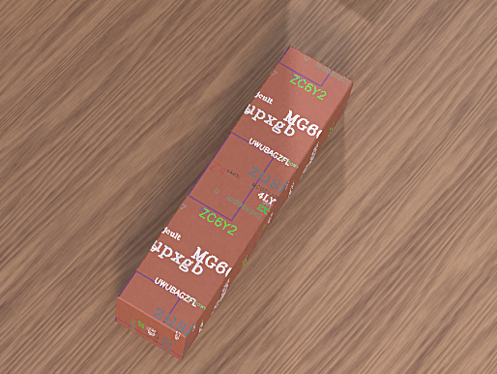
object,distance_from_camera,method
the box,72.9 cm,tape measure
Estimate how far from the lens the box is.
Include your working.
Depth ≈ 72.9 cm (from the question)
There's nothing to calculate: the depth is 72.9 cm.
